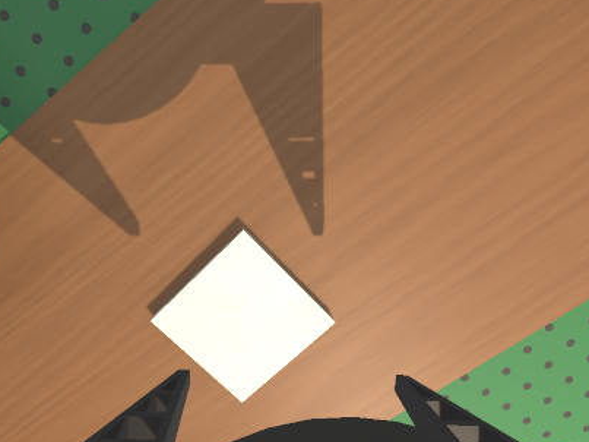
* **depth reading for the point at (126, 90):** 17.6 centimetres.
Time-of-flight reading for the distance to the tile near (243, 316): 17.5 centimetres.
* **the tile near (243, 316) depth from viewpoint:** 17.5 centimetres.
